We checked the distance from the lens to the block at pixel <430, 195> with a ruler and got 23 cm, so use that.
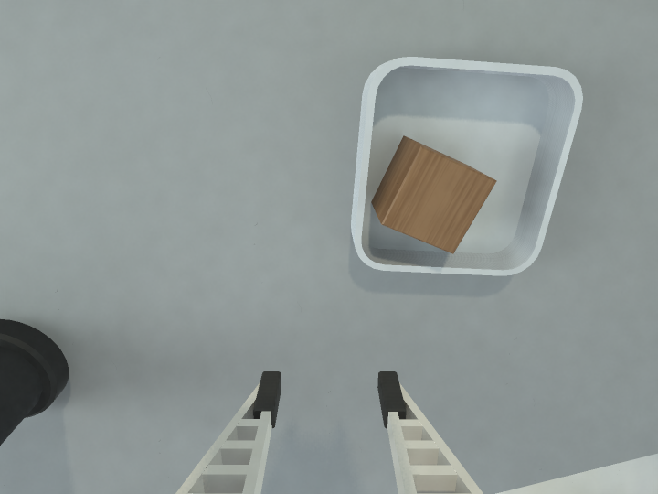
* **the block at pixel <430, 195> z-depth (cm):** 23
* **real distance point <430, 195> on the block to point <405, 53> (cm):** 9.5
